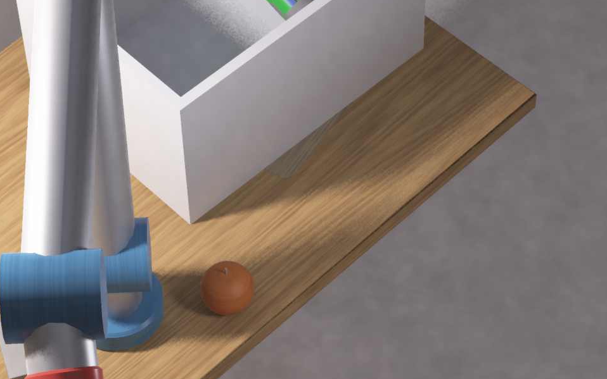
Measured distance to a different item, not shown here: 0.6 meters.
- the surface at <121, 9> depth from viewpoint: 2.98 meters
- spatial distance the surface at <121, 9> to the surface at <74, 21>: 0.71 meters
